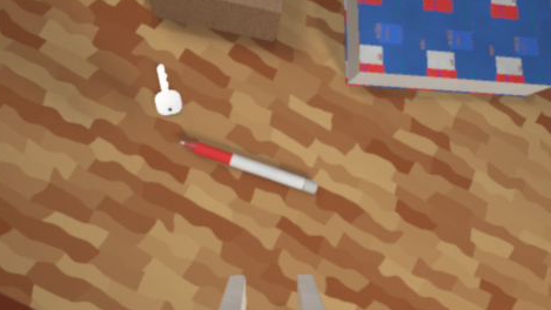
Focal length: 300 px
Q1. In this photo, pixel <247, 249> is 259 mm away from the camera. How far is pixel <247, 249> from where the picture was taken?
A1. 259 mm

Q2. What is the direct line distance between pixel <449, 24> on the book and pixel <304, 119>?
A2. Approximately 163 mm

